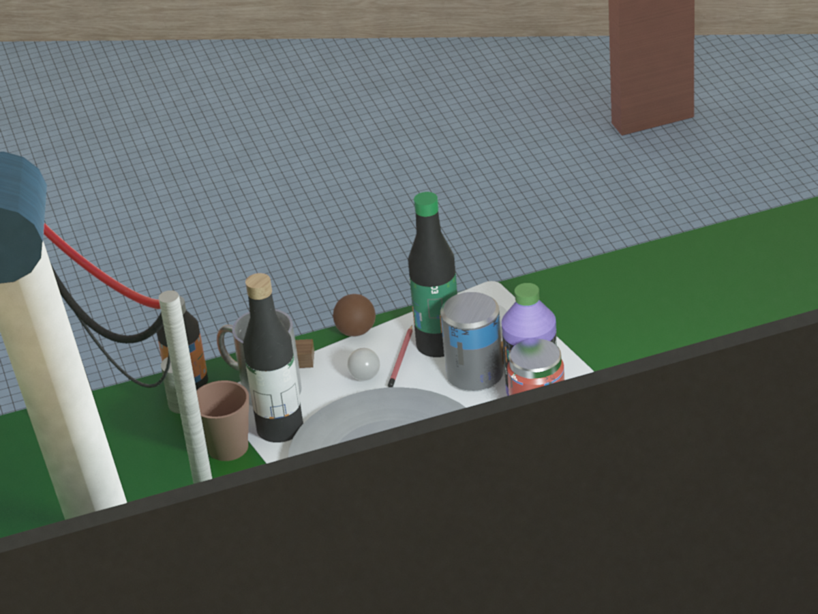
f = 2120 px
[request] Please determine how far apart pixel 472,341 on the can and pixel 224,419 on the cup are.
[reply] Around 0.32 metres
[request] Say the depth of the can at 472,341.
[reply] Around 2.65 metres
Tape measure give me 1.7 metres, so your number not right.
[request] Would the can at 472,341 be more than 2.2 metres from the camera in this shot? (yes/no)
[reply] No
